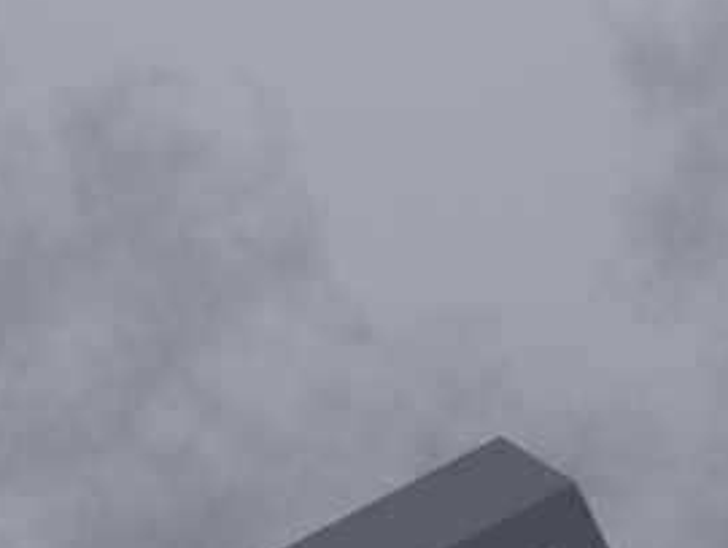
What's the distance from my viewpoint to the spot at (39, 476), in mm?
215 millimetres
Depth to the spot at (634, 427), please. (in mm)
224 millimetres
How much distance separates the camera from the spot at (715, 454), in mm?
225 millimetres
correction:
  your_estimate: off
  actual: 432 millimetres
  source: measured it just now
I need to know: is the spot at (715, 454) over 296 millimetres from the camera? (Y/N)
Y
